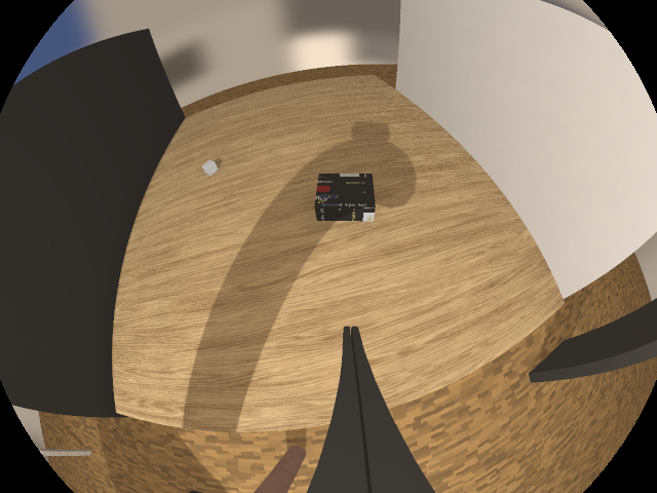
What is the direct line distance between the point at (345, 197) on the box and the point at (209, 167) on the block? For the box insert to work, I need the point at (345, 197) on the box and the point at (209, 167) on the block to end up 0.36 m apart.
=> 0.358 m.
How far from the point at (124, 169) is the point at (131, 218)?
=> 0.141 m.
